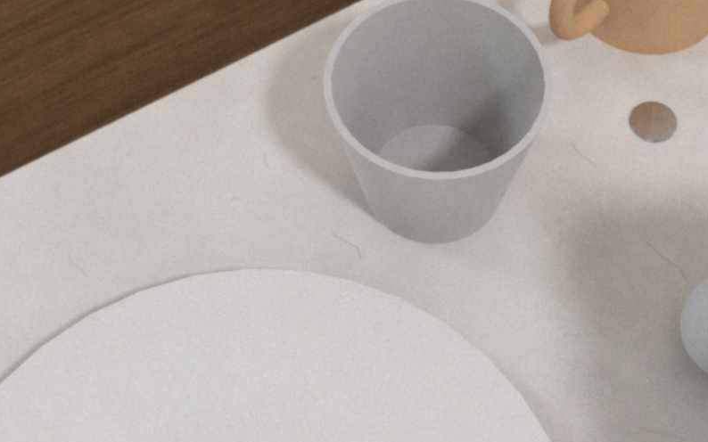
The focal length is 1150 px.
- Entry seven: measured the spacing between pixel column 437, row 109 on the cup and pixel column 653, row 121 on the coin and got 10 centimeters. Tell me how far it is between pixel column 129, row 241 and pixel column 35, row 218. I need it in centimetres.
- 4.4 centimeters.
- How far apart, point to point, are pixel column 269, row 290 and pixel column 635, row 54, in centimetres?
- 21.1 centimeters.
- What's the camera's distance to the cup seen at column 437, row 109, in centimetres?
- 51.4 centimeters.
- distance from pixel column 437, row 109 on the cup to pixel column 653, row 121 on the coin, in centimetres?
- 10 centimeters.
